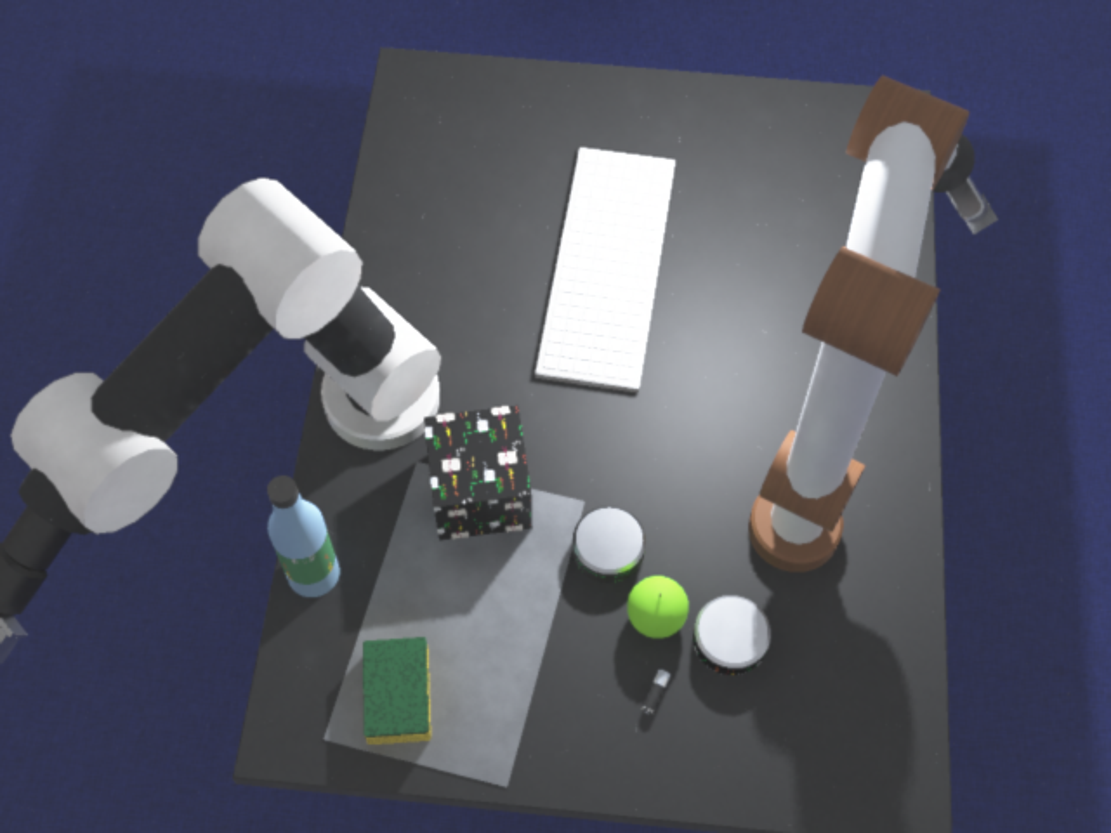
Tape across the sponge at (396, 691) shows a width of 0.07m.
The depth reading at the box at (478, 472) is 1.61m.
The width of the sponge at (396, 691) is 0.07m.
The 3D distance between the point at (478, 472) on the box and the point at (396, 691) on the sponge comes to 0.25m.
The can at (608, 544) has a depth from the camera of 1.63m.
